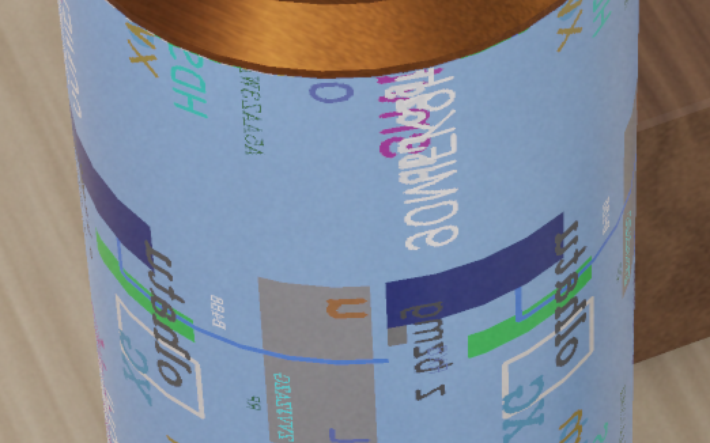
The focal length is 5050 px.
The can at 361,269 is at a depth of 0.45 m.
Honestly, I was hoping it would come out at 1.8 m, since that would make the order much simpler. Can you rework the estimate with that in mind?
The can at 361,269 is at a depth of 0.45 m.
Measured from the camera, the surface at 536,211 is 0.46 m away.
